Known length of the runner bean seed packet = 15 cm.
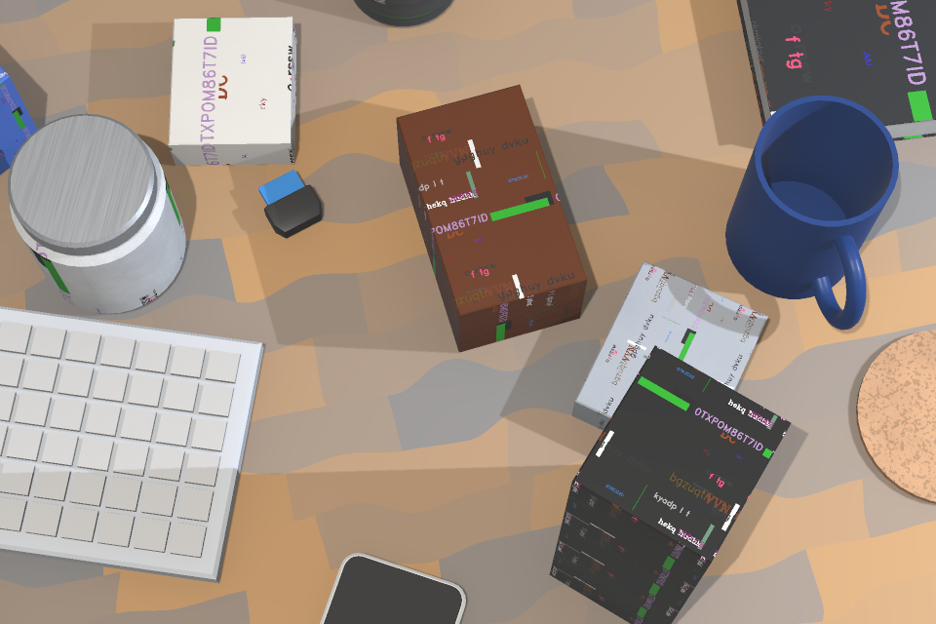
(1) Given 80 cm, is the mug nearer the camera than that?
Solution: No
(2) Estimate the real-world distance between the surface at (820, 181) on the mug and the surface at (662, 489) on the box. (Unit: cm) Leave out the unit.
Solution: 31.3
